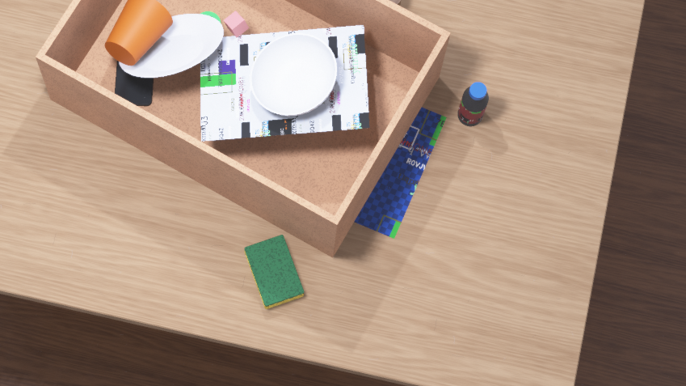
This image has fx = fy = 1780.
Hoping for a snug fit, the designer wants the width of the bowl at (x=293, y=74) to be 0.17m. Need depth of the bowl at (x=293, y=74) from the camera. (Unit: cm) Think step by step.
Actual size ≈ 15.0 cm
Endpoints: (250, 74), (335, 74)
Apparent size = 335 - 250 = 85 px
Depth = focal length * actual size / apparent size = 1780 * 15.0 / 85 = 314.1 cm
